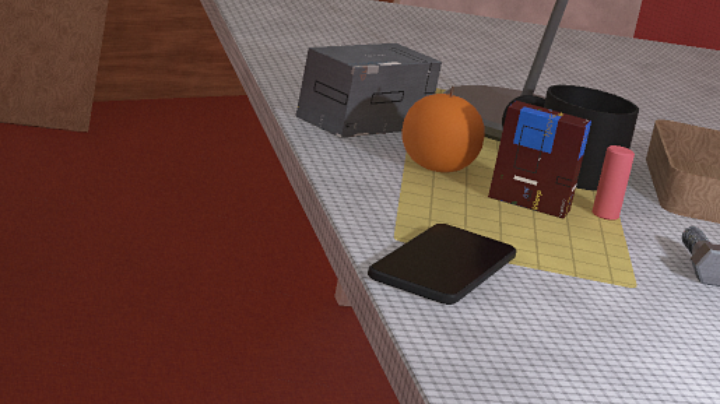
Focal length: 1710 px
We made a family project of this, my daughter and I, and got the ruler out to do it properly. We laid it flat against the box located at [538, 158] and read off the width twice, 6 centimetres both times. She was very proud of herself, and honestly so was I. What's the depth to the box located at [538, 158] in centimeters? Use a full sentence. In camera coordinates, the box located at [538, 158] has a depth of 124 centimetres.
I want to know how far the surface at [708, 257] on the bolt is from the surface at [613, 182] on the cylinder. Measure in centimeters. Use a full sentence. Measured in 3D, the distance from the surface at [708, 257] on the bolt to the surface at [613, 182] on the cylinder is 12 centimetres.
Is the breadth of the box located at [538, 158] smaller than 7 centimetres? Yes.
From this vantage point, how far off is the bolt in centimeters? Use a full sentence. The bolt is at a depth of 116 centimetres.
